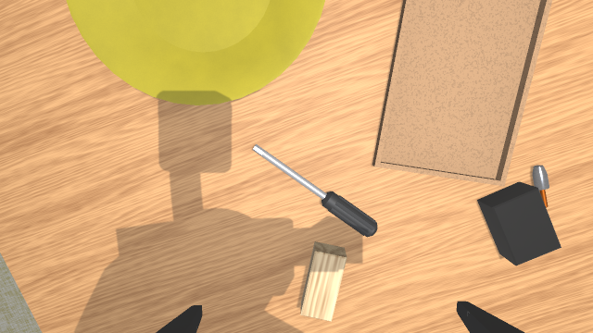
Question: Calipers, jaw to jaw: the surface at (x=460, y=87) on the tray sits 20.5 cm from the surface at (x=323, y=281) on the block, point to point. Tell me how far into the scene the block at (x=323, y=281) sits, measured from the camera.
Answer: approx. 29.3 cm

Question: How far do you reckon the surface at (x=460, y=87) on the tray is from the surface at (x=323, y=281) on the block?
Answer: 20.5 cm

